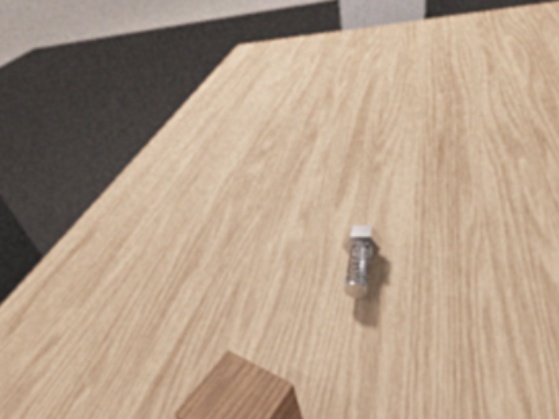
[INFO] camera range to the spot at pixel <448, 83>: 43.6 cm
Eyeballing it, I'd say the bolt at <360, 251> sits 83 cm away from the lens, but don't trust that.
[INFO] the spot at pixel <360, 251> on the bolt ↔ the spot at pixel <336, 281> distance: 2.2 cm
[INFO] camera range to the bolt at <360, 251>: 25.1 cm
